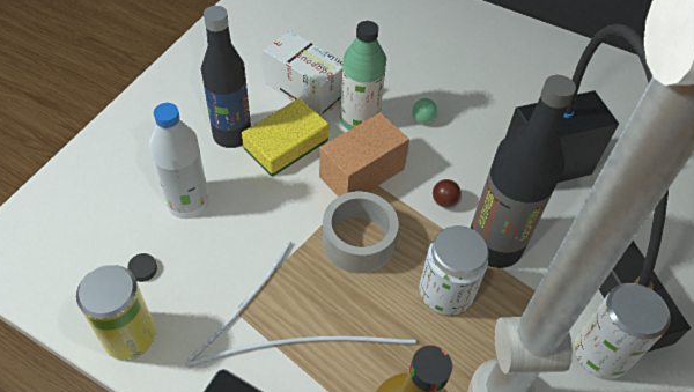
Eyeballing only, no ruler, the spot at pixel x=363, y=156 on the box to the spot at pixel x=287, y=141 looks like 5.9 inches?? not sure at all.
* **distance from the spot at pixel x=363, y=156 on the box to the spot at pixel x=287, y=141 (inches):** 4.8
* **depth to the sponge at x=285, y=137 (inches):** 38.7
